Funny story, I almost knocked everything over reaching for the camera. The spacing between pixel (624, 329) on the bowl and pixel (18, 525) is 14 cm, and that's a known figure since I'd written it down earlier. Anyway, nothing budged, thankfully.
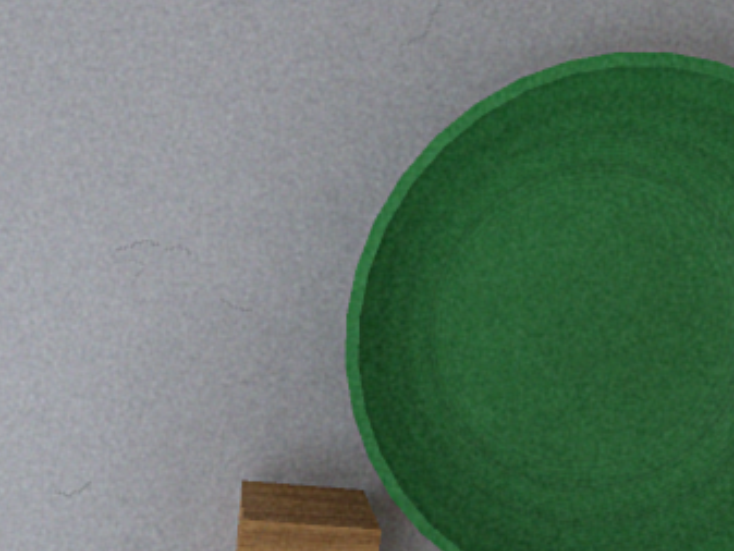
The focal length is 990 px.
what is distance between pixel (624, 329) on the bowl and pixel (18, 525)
14 cm.

